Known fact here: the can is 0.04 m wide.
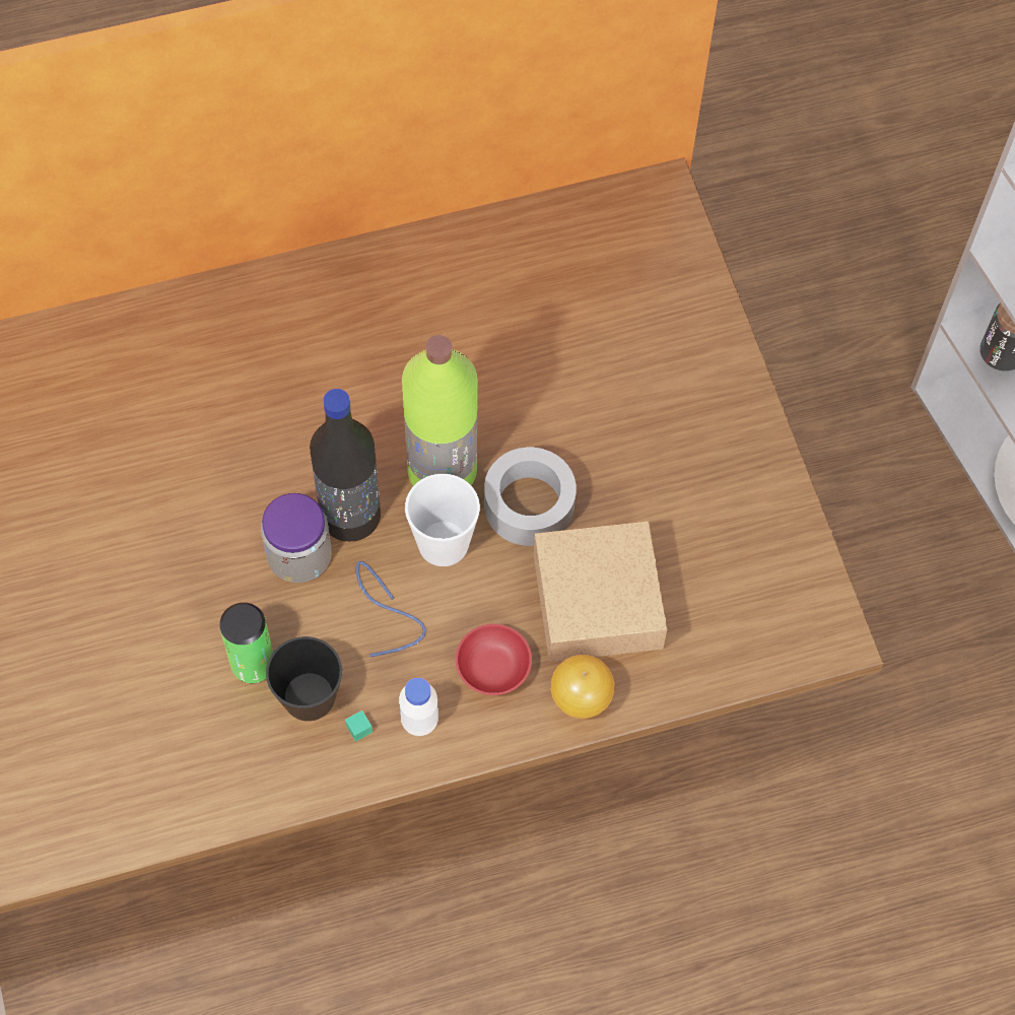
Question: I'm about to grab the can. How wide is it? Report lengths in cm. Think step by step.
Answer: Actual size = 4.0 cm, as given
Answer: 4.0 cm
